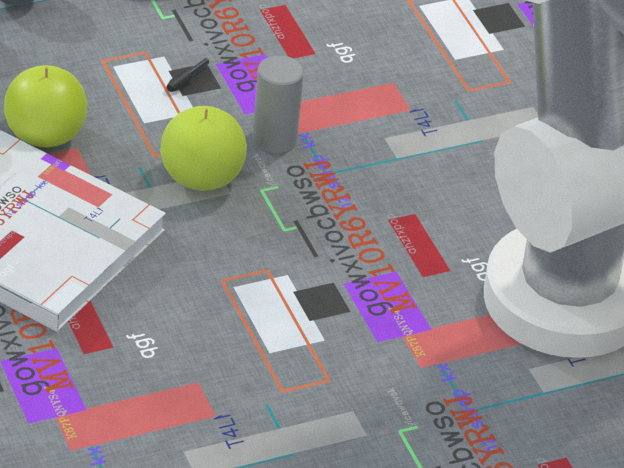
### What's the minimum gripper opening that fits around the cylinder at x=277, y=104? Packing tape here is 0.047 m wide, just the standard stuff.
0.04 m

